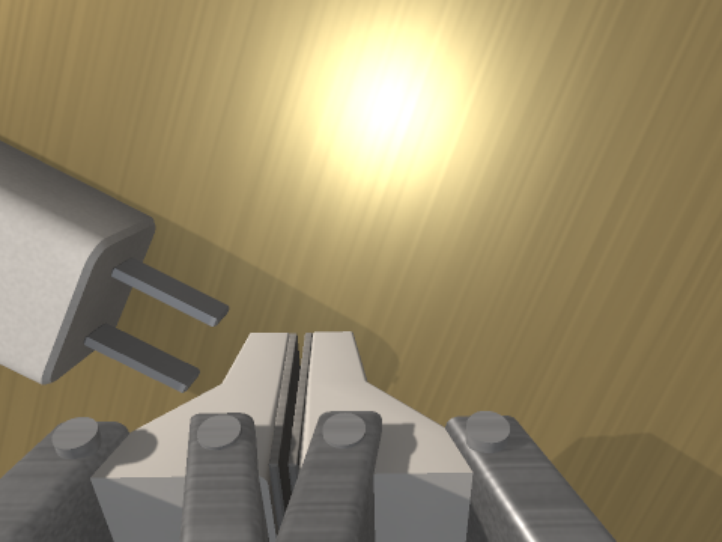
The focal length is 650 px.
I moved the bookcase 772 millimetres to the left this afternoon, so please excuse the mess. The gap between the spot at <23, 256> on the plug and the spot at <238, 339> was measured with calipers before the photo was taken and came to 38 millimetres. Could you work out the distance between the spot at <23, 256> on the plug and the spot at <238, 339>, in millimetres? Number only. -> 38
